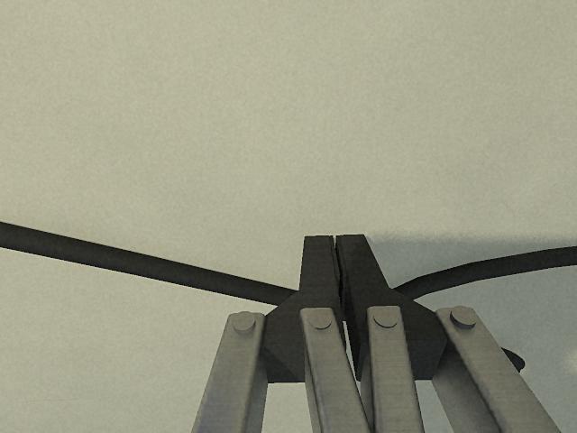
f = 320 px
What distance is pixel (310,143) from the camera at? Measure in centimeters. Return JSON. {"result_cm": 7.6}
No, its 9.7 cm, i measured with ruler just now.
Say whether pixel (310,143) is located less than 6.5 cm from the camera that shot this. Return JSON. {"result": false}
